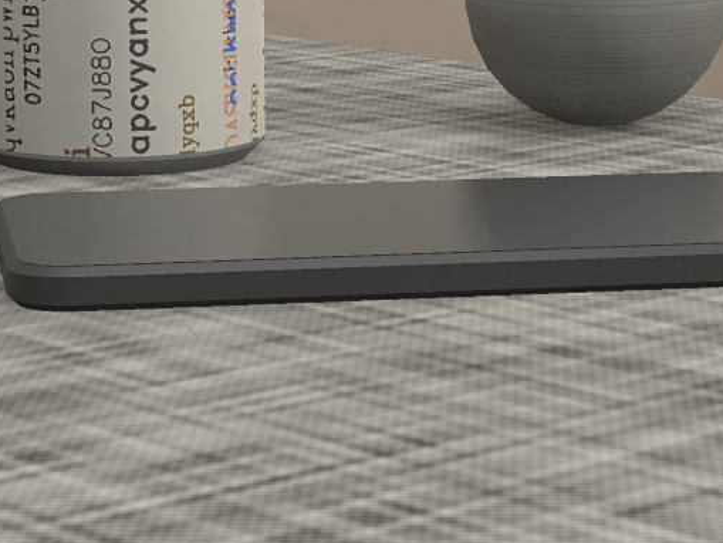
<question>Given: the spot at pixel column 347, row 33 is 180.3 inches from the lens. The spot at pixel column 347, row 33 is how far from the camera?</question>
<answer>180.3 inches</answer>
